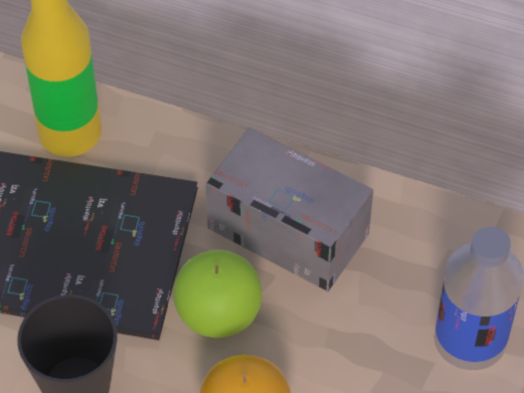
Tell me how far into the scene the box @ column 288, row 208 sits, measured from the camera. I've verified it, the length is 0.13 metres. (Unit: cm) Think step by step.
Actual span = 13.0 cm, as given
Endpoints: (216, 170), (360, 245)
Span in pixels = sqrt((360 - 216)^2 + (245 - 170)^2) = 162 px
Focal length: about 1730 px
Distance = focal length * actual span / span in pixels = 1730 * 13.0 / 162 = 138.8 cm
